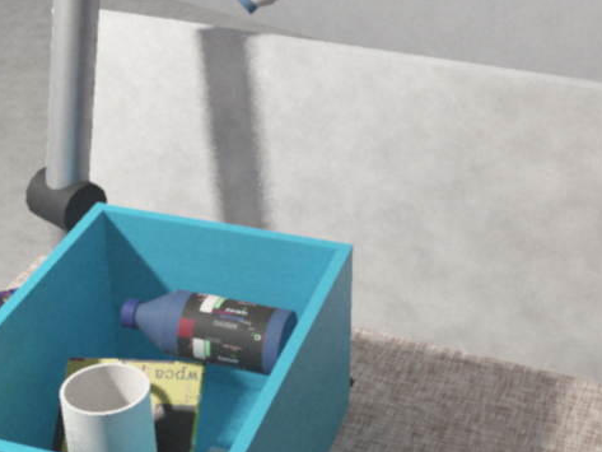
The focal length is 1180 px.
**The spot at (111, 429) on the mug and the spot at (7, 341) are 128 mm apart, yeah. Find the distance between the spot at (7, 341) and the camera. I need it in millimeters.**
The distance from the camera to the spot at (7, 341) is 932 mm.

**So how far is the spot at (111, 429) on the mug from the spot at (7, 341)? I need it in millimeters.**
The distance from the spot at (111, 429) on the mug to the spot at (7, 341) is 128 mm.

